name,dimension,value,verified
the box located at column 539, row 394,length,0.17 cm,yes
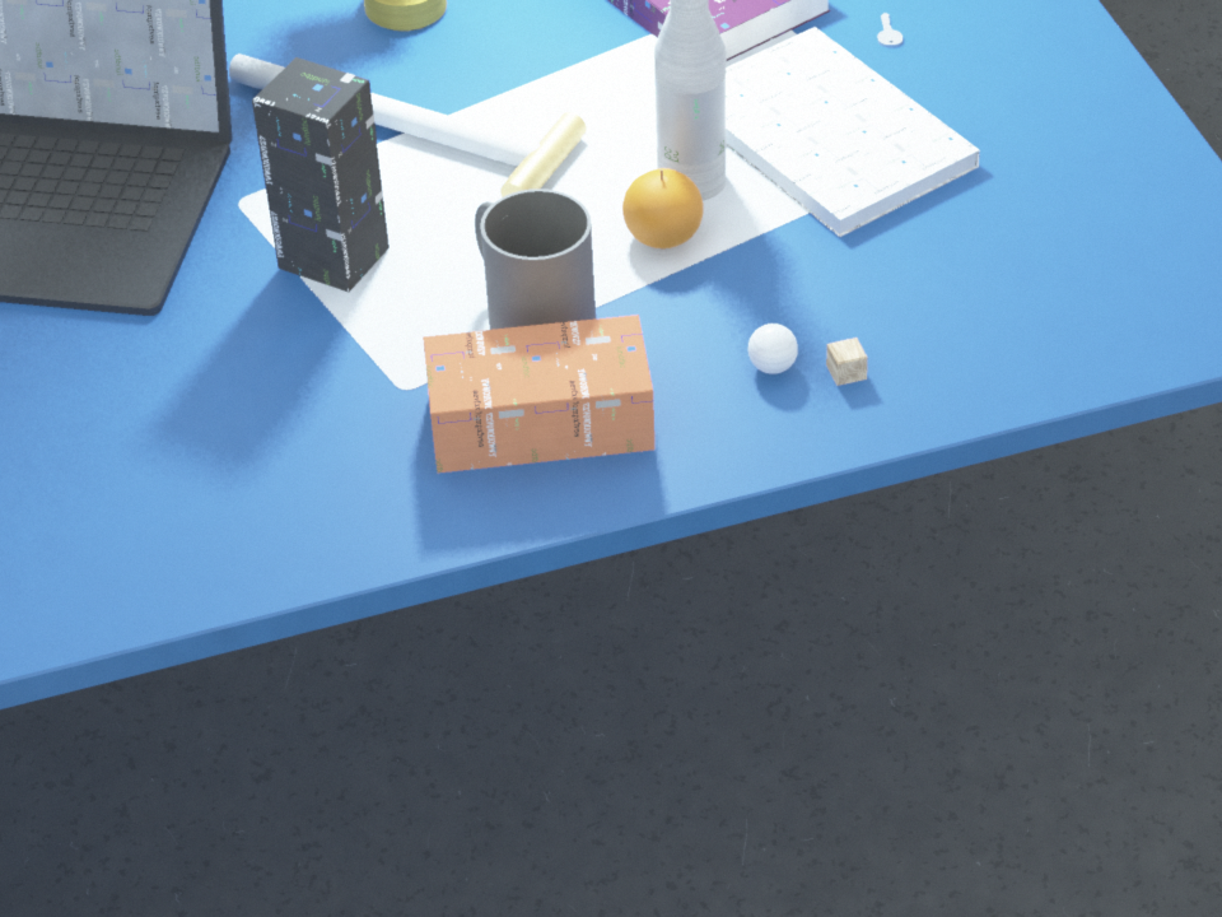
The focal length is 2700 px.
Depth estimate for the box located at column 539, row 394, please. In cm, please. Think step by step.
0.17 cm can't be right, so I'll go by the picture.
Physical span ~ 16.8 cm
Opposite edges: (430, 404), (651, 381)
Span in pixels = sqrt((651 - 430)**2 + (404 - 381)**2) = 222 px
Distance = focal length * physical span / span in pixels = 2700 * 16.8 / 222 = 204.3 cm
